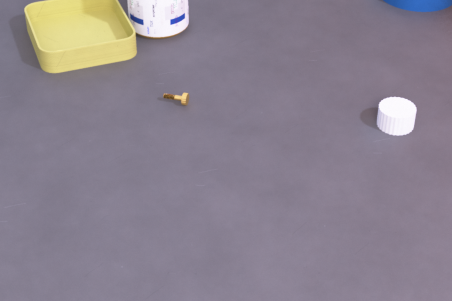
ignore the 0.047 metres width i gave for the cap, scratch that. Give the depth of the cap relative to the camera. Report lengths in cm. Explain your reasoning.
Actual size: about 3.4 cm
Opposite edges: (377, 113), (414, 118)
Size in the image = sqrt((414 - 377)^2 + (118 - 113)^2) = 37 px
Focal length: about 840 px
Distance from the camera = focal length * actual size / size in the image = 840 * 3.4 / 37 = 77.2 cm
